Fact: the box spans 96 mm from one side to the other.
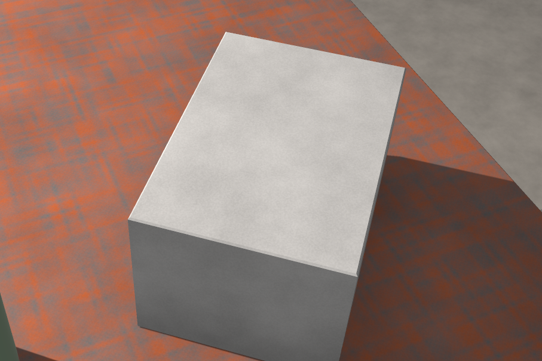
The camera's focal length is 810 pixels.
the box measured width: 96 mm
